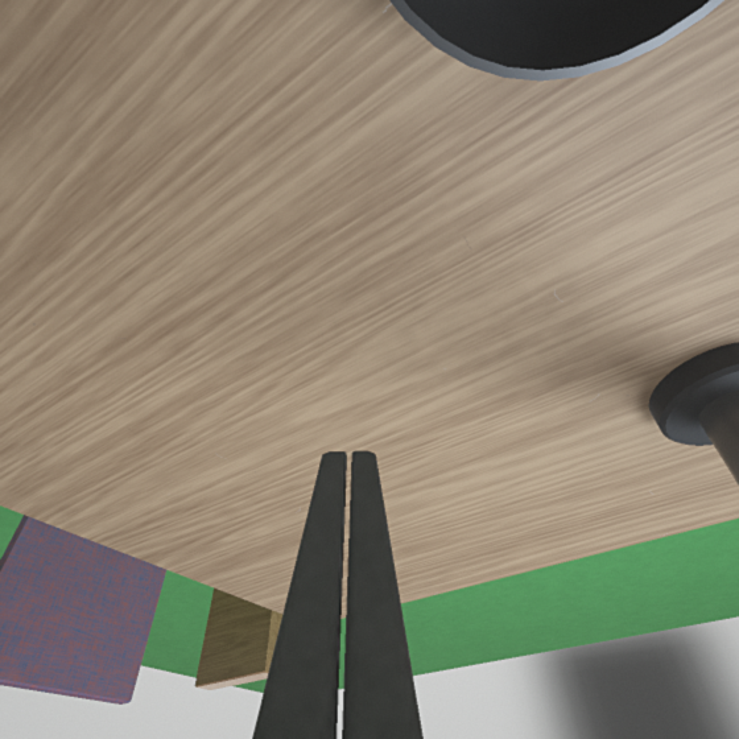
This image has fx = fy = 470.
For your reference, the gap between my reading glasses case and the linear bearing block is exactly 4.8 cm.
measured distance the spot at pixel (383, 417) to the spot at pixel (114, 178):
22 cm.
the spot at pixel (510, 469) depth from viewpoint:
40.3 cm.
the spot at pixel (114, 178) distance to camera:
21.7 cm.
